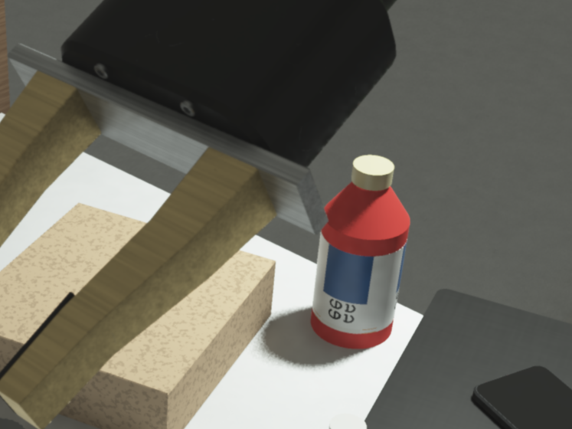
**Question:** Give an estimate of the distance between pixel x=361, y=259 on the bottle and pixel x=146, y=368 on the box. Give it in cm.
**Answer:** 18.8 centimetres

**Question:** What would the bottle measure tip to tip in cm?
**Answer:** 15.2 centimetres

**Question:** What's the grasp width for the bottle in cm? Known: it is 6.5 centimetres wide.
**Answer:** 6.5 centimetres

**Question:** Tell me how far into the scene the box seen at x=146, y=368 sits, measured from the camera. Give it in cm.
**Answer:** 85 centimetres

